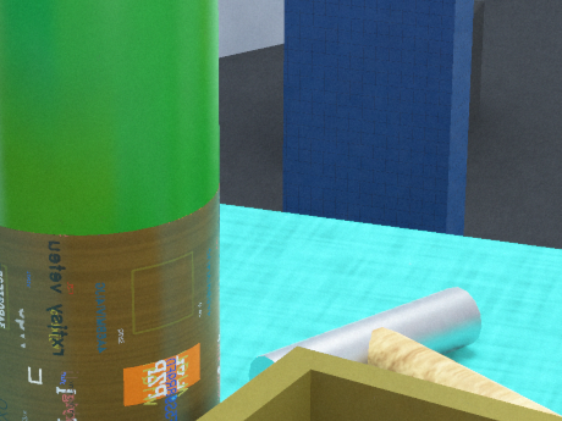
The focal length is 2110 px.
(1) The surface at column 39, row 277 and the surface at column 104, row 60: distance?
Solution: They're about 3 in apart.
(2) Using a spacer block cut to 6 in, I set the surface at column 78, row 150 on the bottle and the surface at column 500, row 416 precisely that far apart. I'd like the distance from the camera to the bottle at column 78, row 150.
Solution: 25.6 in.
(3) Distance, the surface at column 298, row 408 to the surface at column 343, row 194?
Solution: I get 76.6 in.
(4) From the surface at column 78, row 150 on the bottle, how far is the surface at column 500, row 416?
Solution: Straight line: 6 in.
